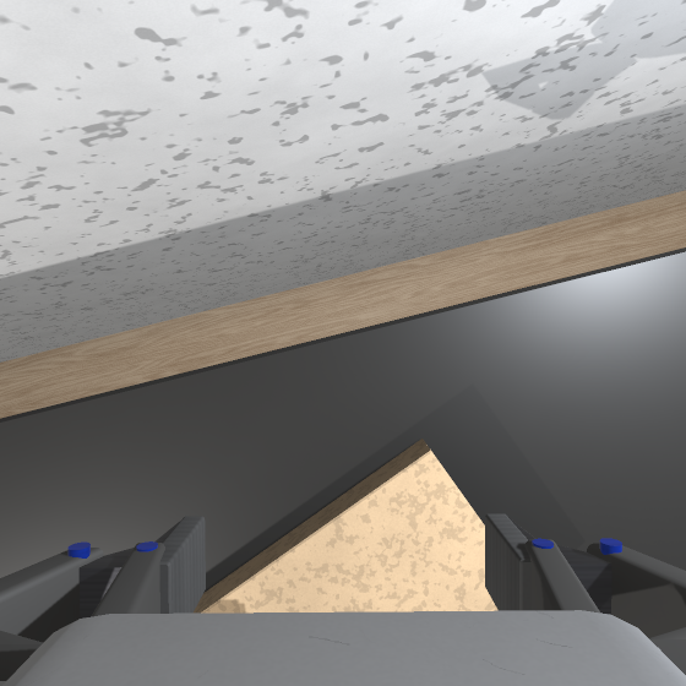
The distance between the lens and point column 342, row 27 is 184 millimeters.
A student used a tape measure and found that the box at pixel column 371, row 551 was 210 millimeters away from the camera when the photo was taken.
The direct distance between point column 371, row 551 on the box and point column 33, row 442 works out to 154 millimeters.
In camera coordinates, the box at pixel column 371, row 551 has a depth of 210 millimeters.
